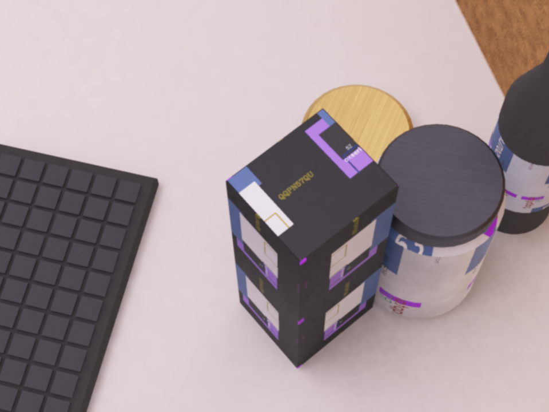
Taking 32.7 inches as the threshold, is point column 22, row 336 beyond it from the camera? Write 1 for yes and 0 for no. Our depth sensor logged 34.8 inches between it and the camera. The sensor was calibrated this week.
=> 1
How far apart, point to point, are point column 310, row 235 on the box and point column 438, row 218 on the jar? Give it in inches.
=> approx. 4.8 inches
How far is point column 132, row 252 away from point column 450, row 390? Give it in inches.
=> approx. 11.2 inches
